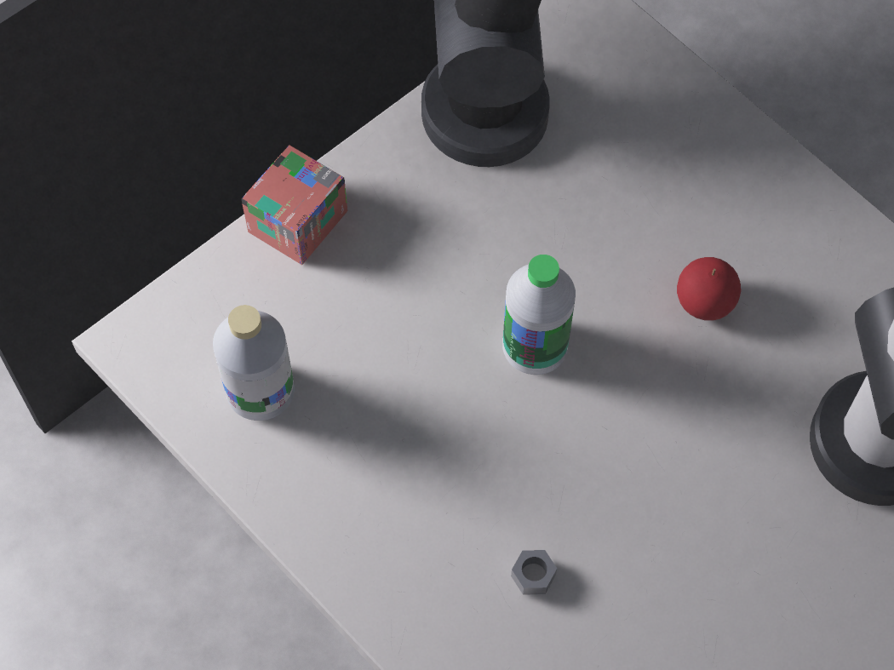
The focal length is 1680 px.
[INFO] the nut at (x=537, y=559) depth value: 1.65m
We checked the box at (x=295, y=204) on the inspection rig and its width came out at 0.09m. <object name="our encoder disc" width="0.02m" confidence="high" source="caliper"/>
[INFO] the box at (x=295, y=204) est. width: 0.09m
